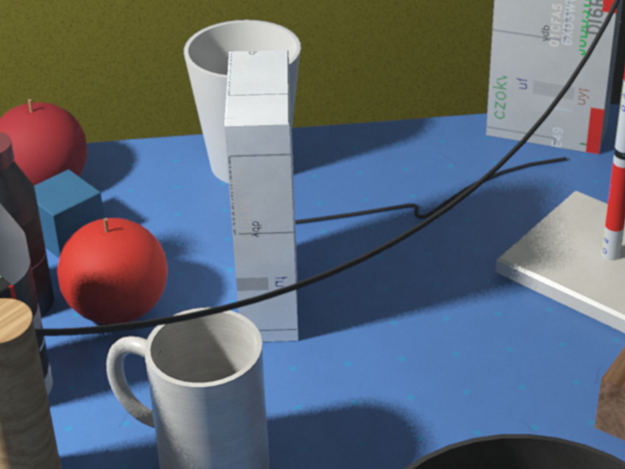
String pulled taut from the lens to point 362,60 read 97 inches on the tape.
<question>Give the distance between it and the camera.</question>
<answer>Point 362,60 is at a depth of 97 inches.</answer>
